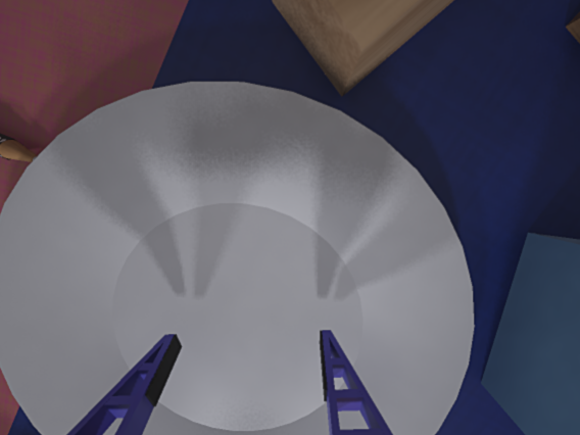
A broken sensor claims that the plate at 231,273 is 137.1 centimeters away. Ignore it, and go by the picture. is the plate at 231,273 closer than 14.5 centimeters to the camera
yep

